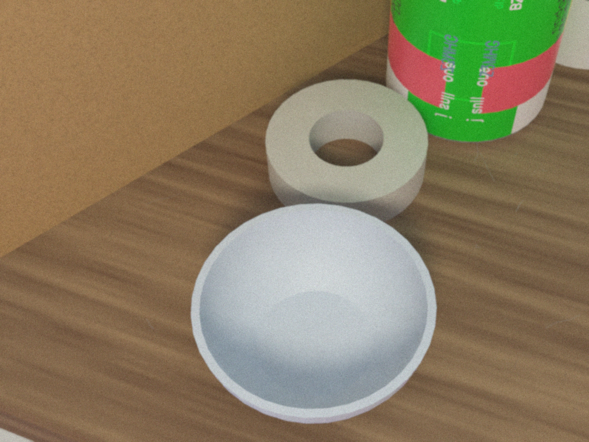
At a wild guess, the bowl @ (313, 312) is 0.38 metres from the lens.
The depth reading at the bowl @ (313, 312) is 0.34 metres.
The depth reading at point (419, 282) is 0.31 metres.
